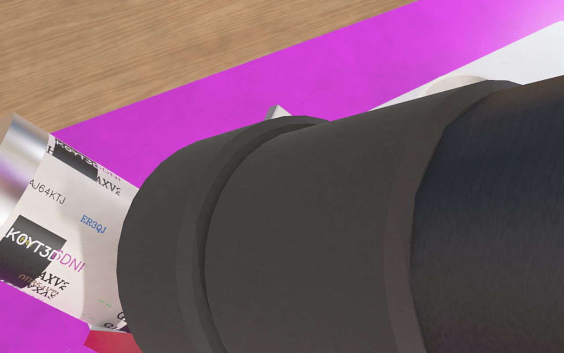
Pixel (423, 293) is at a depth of 113 mm.
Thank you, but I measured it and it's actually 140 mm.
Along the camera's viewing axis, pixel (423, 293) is 140 mm out.
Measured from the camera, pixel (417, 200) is 145 mm away.
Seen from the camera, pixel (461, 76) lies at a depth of 675 mm.
